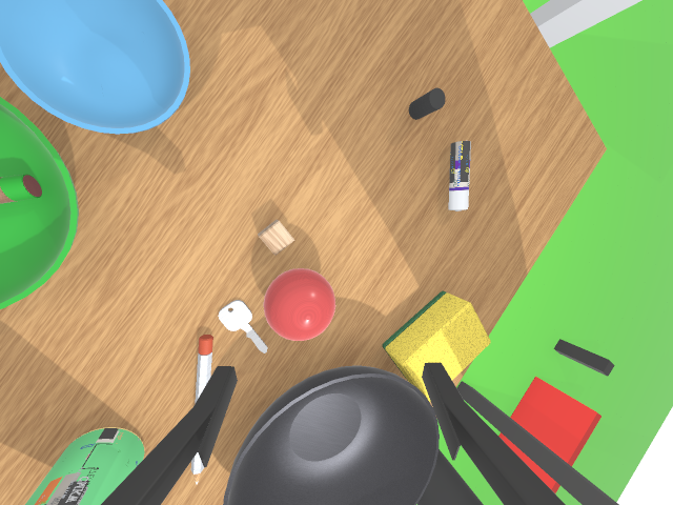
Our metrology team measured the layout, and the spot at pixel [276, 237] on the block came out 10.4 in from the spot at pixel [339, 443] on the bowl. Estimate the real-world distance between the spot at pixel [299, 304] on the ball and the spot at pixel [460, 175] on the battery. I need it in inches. 8.9 in.
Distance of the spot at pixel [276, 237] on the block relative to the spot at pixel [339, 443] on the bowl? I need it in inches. 10.4 in.
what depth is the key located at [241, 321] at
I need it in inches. 10.1 in.
